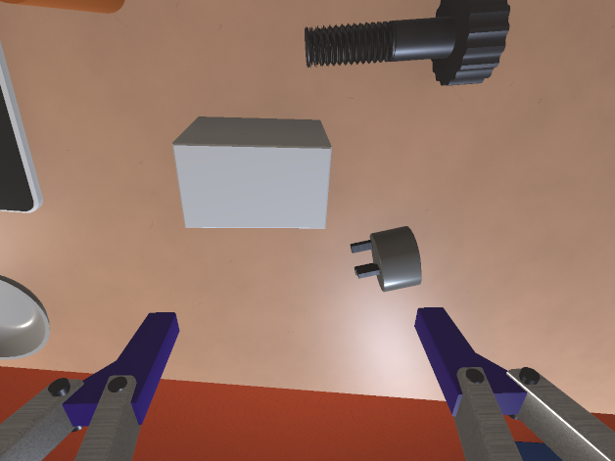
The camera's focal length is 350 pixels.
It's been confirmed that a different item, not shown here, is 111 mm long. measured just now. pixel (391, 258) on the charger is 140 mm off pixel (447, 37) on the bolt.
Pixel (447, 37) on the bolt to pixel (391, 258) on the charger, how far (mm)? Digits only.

140

